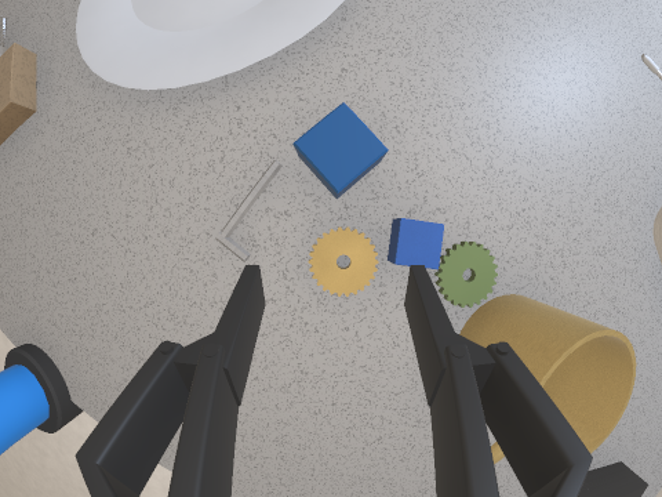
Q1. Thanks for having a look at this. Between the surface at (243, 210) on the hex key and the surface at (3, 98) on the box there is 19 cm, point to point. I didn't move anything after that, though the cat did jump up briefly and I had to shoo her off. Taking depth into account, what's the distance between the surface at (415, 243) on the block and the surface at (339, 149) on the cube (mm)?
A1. ~48 millimeters

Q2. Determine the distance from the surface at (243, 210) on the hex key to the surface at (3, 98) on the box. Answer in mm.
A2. 190 millimeters

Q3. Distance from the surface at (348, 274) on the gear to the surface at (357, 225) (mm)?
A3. ~23 millimeters

